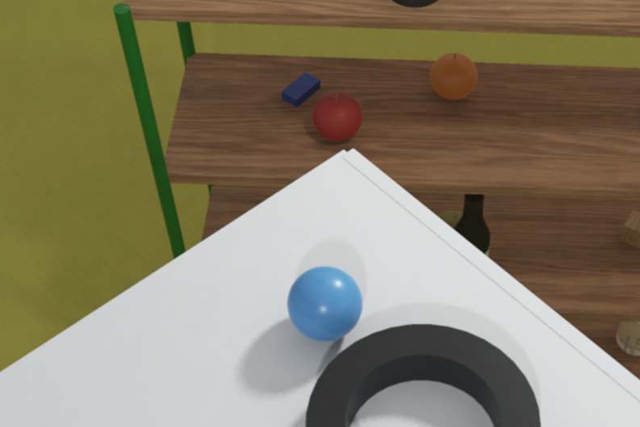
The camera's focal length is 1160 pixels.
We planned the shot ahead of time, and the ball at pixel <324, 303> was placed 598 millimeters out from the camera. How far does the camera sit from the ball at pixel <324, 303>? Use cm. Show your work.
Distance from the camera = 59.8 cm (from the question)
There's nothing to calculate: the depth is 59.8 cm.
